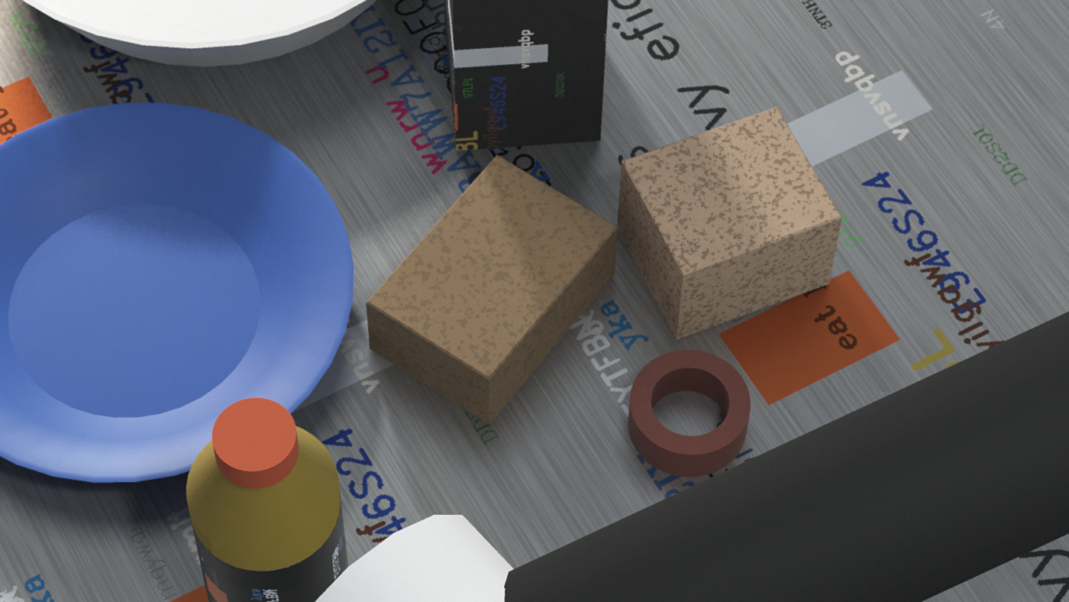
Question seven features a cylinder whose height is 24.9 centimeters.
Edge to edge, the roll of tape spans 4.9 centimeters.
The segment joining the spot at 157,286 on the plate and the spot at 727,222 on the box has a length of 24.3 centimeters.
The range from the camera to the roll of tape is 109.8 centimeters.
